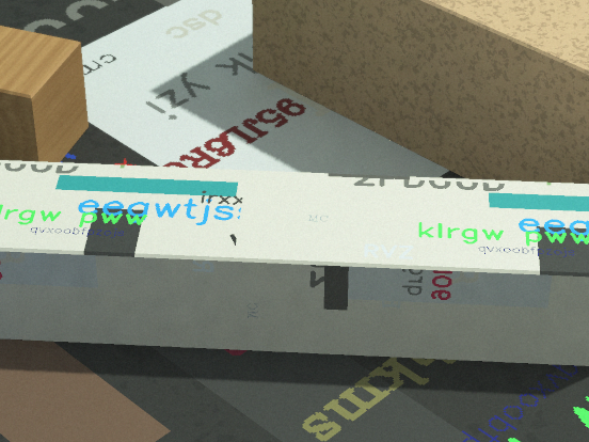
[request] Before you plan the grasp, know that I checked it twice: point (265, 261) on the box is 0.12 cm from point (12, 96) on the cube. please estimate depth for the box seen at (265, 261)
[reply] 0.465 m
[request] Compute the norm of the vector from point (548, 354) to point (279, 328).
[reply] 0.081 m
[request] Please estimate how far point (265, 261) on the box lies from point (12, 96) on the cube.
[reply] About 0.12 m, going by the photo. Is 0.12 cm a typo?
